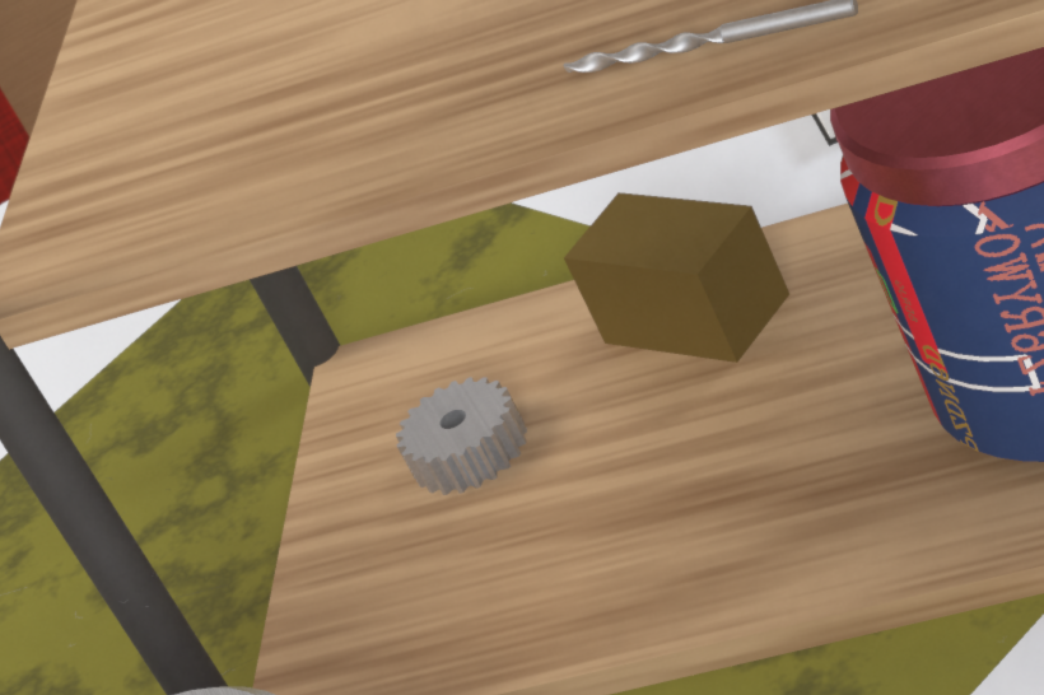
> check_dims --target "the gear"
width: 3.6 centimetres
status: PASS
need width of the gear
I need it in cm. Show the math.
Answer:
True size = 3.6 cm, as given
So the width is 3.6 cm.
